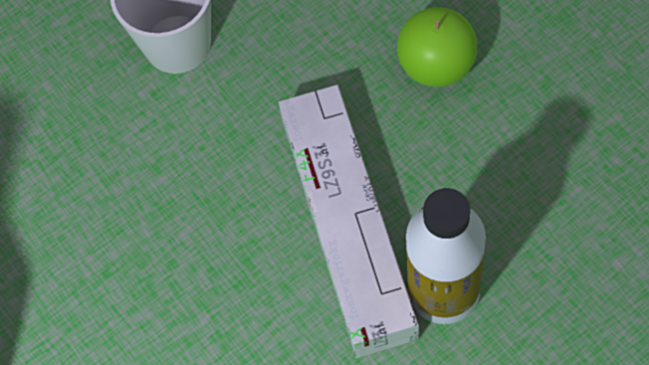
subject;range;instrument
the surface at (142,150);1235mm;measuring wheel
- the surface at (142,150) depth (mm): 1235
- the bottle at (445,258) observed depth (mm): 1029
